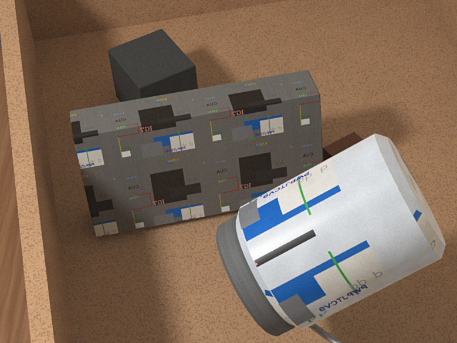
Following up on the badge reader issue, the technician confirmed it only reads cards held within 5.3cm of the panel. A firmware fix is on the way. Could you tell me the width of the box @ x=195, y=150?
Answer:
10cm or so.
